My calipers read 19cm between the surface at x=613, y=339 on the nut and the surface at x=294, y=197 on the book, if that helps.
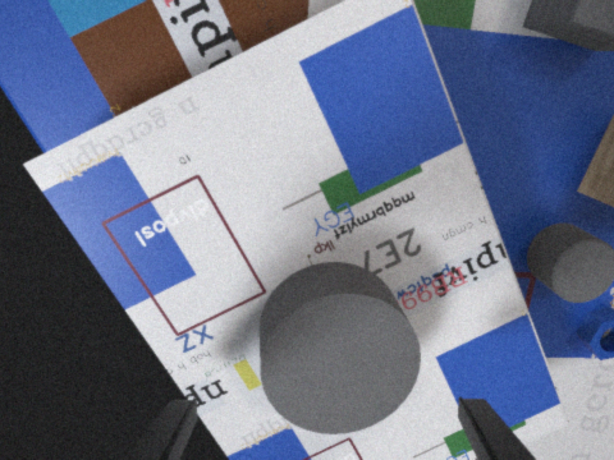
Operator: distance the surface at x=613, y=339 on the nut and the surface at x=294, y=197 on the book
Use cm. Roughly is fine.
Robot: 19
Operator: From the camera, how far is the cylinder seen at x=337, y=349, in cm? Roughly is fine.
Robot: 18
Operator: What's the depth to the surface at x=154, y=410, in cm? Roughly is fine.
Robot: 136
